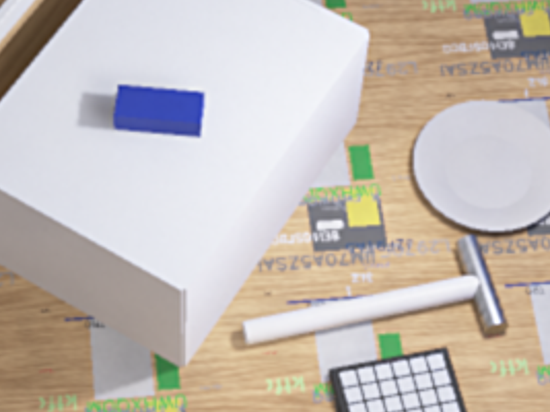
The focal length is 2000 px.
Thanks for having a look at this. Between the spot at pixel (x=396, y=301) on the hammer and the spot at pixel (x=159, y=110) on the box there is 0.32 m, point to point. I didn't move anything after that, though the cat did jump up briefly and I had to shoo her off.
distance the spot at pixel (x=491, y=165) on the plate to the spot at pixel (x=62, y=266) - 0.49 m
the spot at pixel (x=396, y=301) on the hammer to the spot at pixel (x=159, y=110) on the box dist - 0.32 m
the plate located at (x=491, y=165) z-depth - 2.17 m
